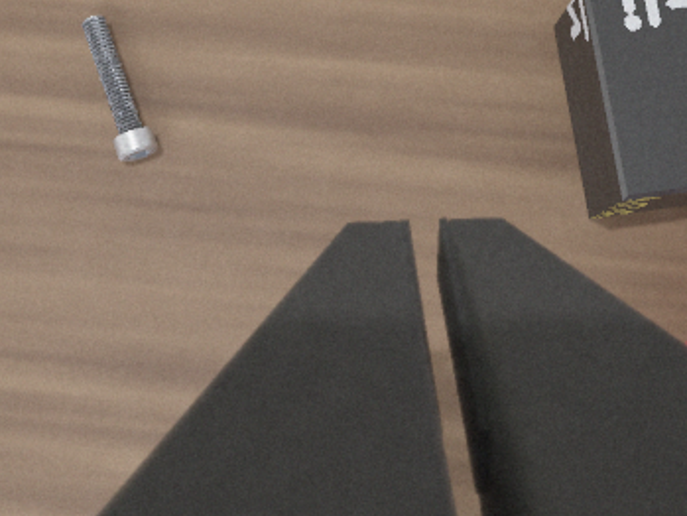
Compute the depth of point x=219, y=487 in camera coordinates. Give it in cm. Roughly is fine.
about 6 cm
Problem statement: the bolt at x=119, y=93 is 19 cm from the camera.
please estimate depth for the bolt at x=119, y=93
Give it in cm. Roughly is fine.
19 cm
